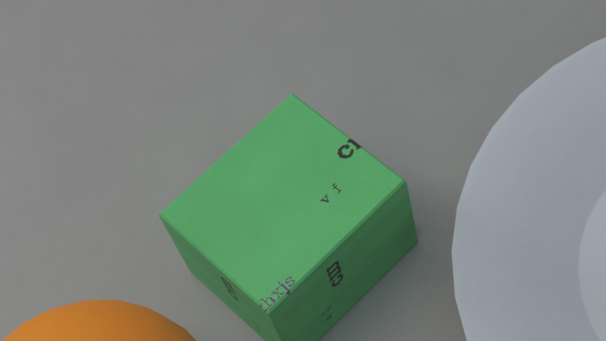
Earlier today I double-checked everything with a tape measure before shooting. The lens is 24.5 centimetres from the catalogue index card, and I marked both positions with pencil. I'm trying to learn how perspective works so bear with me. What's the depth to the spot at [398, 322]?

42.6 centimetres

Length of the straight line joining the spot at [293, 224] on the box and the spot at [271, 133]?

3.7 centimetres

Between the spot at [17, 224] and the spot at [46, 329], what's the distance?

11.4 centimetres

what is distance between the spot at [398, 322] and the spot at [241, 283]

6.4 centimetres

